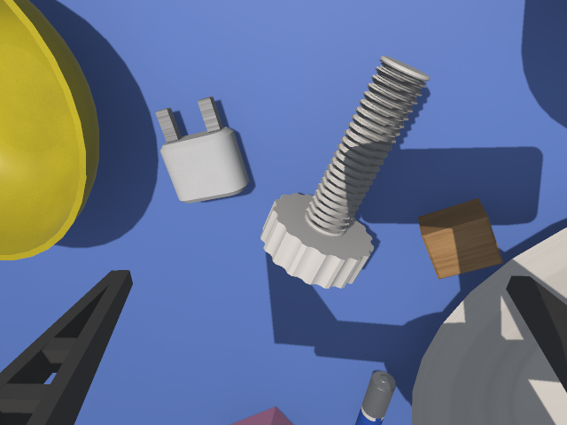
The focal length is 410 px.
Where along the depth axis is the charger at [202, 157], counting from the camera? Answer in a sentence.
The camera sees the charger at [202, 157] at a depth of 18.4 centimetres.

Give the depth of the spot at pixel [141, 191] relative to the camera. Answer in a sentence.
The range from the camera to the spot at pixel [141, 191] is 22.1 centimetres.

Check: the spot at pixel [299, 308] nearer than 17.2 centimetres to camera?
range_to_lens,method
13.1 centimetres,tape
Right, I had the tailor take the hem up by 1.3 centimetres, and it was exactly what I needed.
Yes.

